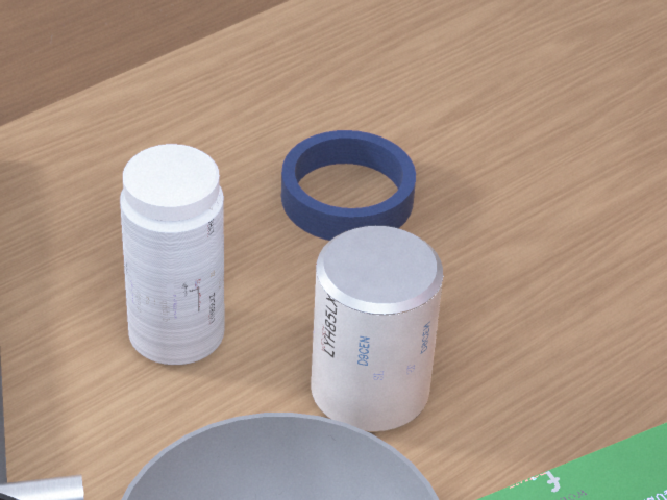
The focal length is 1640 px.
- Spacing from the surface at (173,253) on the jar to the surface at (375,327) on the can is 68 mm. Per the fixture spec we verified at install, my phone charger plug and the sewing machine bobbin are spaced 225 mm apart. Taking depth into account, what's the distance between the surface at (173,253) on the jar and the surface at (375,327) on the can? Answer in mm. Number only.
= 68
